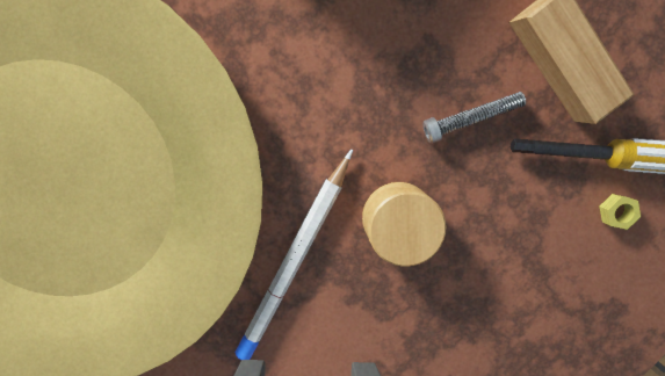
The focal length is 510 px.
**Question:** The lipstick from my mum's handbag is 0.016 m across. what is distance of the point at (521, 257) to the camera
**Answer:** The point at (521, 257) sits about 0.29 m away.

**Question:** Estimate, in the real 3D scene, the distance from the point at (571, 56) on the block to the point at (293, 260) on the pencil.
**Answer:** About 0.167 m, straight-line.

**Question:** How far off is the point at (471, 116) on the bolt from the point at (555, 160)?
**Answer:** Roughly 0.056 m.

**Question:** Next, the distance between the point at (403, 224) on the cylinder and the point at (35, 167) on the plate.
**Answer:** Roughly 0.189 m in a straight line.

